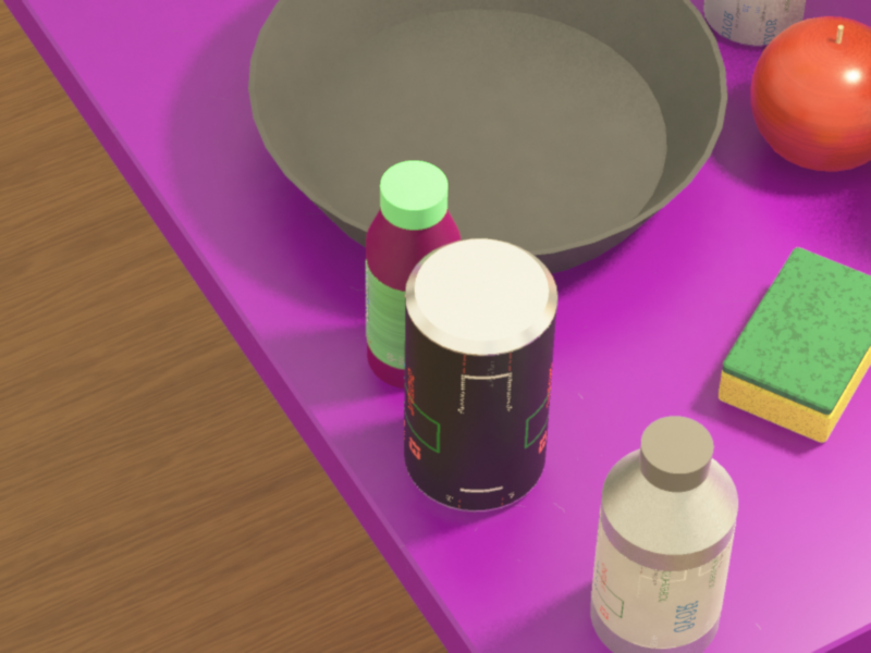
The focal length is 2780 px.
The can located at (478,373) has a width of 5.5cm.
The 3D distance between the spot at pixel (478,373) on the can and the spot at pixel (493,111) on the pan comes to 23.3cm.
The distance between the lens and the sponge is 111cm.
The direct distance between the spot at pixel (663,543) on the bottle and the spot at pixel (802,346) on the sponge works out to 15.9cm.
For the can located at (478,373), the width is 5.5cm.
